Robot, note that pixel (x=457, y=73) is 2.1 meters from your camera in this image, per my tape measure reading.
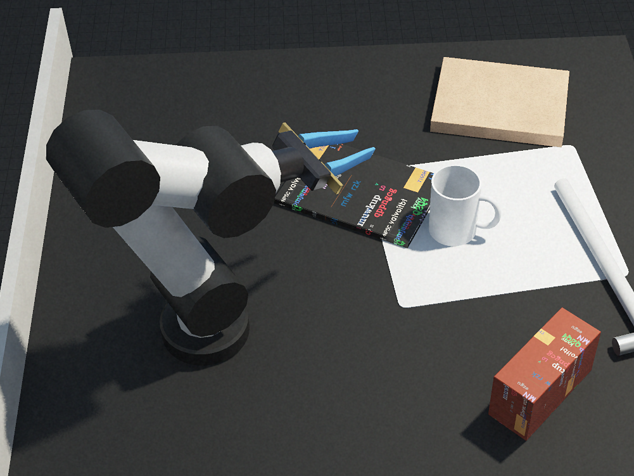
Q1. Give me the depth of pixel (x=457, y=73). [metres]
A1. 2.1 meters

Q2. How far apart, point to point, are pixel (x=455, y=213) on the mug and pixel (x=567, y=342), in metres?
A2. 0.29 meters

